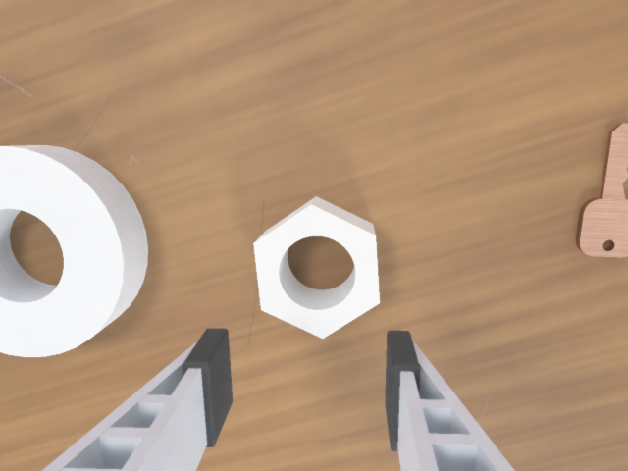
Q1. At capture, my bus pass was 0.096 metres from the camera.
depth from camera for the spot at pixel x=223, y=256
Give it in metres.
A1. about 0.172 metres

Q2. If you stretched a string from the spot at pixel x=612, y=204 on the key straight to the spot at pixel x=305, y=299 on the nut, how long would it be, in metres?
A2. about 0.108 metres

